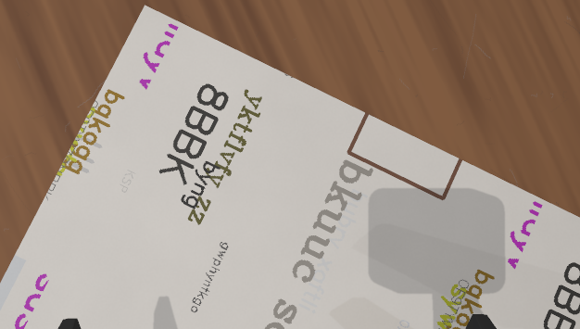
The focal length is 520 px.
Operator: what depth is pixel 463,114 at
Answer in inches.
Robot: Approx. 8 inches
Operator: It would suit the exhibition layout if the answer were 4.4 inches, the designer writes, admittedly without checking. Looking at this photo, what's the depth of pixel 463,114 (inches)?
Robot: Approx. 8 inches
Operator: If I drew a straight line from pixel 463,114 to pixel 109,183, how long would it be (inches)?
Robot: Approx. 5.3 inches
